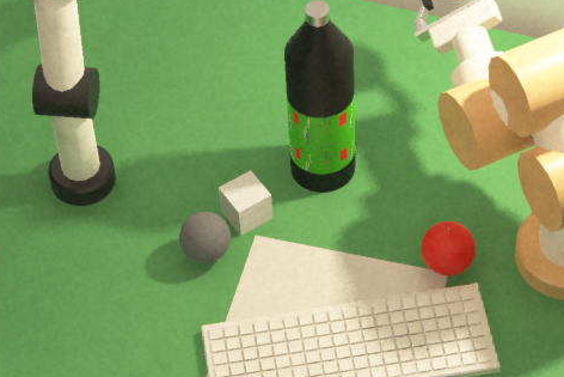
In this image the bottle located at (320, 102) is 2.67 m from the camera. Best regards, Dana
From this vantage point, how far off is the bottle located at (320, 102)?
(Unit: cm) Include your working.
Depth = 267.0 cm (given)
No estimate is needed, so the answer is 267.0 cm.
